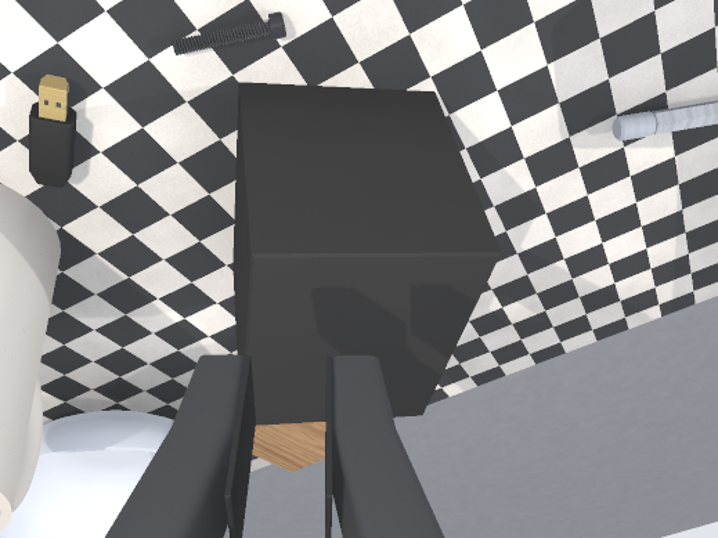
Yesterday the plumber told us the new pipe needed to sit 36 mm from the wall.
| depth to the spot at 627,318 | 374 mm. |
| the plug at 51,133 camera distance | 209 mm. |
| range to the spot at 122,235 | 262 mm. |
